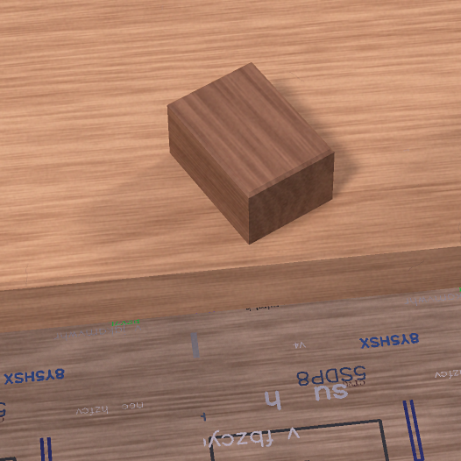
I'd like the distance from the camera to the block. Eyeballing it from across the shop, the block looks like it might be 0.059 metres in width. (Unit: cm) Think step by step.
Actual size: about 5.9 cm
Edges: (198, 89), (304, 213)
Size in the image = sqrt((304 - 198)^2 + (213 - 89)^2) = 163 px
Focal length: about 2040 px
Depth = focal length * actual size / size in the image = 2040 * 5.9 / 163 = 73.8 cm
